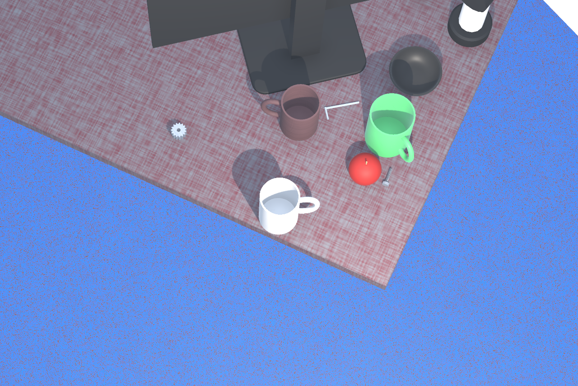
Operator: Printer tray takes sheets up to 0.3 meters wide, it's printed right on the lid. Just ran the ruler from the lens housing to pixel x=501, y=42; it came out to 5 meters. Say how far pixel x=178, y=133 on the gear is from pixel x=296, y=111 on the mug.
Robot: Roughly 0.3 meters.
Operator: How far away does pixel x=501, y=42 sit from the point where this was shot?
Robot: 5 meters.
